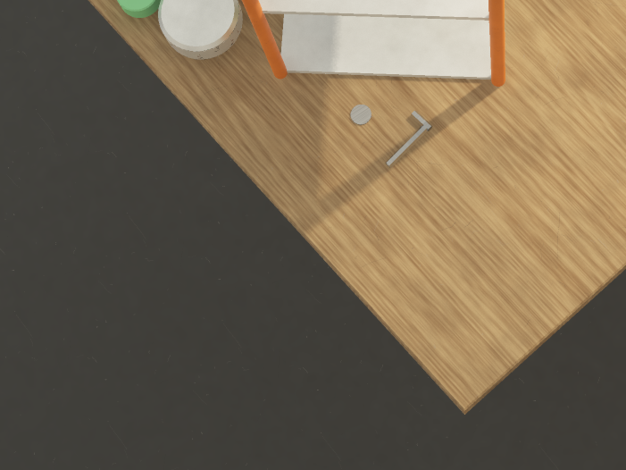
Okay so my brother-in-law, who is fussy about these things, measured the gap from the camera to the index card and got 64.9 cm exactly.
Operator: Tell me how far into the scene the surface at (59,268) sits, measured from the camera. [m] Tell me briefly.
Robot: Approximately 2.56 metres.
